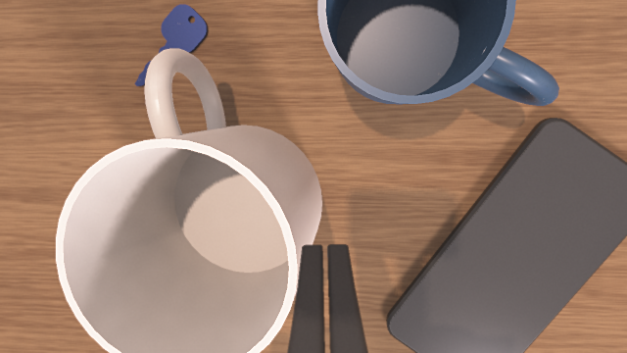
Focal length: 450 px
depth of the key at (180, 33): 24.9 cm
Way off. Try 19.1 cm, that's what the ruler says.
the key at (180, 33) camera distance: 19.1 cm
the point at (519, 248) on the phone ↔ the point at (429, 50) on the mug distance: 9 cm
